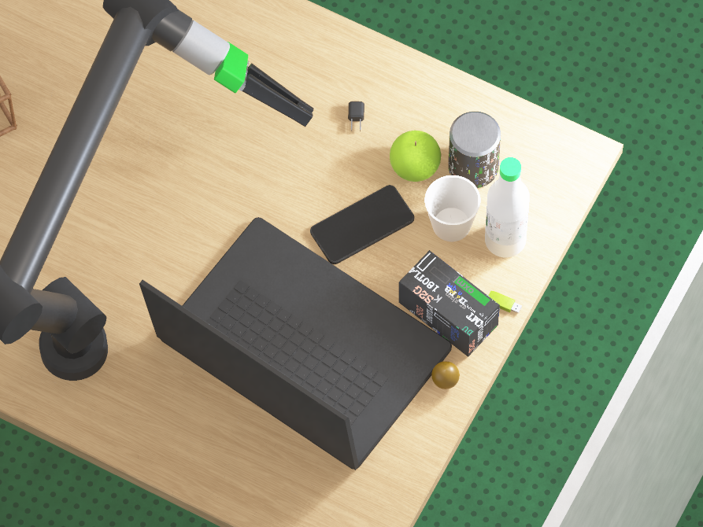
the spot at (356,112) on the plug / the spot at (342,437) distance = 0.58 m
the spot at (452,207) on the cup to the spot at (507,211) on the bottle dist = 0.18 m
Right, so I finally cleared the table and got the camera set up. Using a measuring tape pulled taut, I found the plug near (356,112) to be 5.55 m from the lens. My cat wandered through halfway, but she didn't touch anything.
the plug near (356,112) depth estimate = 5.55 m
